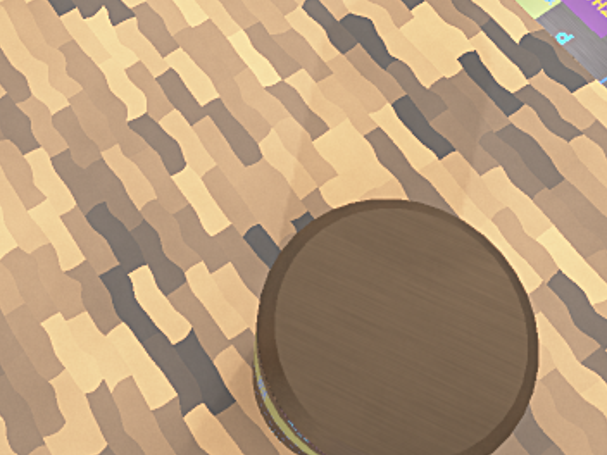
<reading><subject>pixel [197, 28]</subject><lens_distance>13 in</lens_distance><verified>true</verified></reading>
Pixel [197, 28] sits 13 in from the camera.
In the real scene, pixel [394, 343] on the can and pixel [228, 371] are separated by 5 in, point to point.
